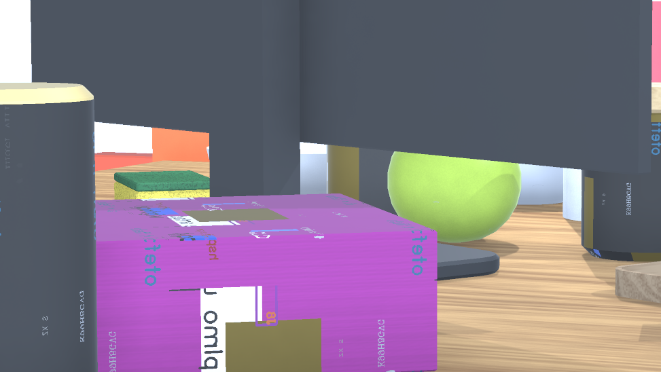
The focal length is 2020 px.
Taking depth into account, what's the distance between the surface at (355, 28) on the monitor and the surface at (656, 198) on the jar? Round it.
Roughly 8 in
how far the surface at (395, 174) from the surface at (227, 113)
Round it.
Roughly 6 in
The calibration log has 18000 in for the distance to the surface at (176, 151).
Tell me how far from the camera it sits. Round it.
Roughly 75 in. The 18000 in figure must have the wrong number or unit.
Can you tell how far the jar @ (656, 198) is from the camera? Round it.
Roughly 46 in
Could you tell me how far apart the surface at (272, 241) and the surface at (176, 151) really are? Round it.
Roughly 43 in
